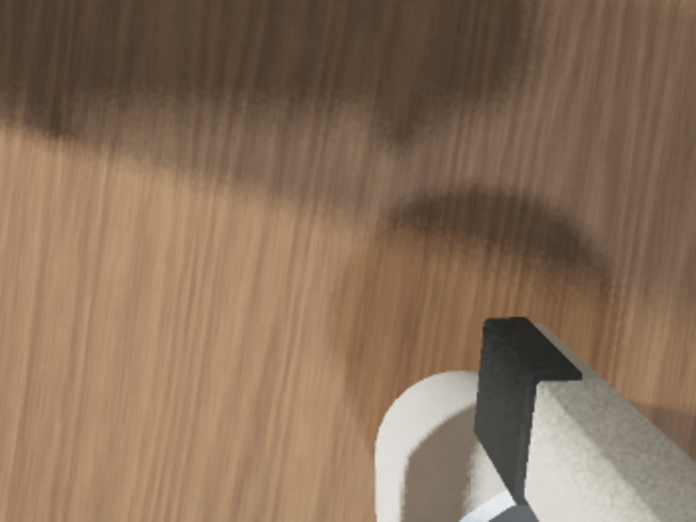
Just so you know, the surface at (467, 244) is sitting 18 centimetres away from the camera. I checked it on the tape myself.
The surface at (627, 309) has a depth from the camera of 18.6 centimetres.
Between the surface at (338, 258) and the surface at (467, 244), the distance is 3.5 centimetres.
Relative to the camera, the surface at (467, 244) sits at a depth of 18 centimetres.
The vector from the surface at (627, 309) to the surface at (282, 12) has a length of 12.2 centimetres.
